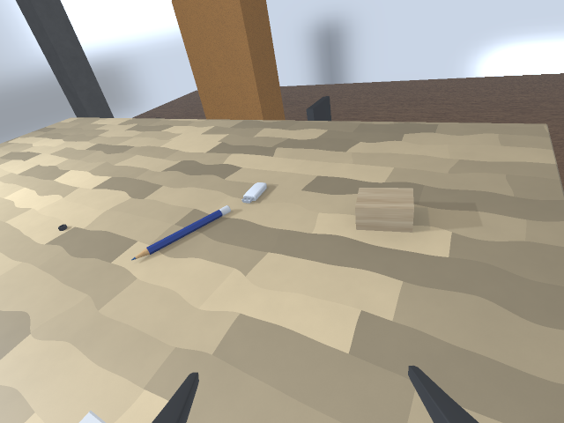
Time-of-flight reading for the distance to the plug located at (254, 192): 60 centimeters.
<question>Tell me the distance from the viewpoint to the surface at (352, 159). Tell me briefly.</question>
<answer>67.2 centimeters.</answer>
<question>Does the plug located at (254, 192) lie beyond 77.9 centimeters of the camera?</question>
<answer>No</answer>
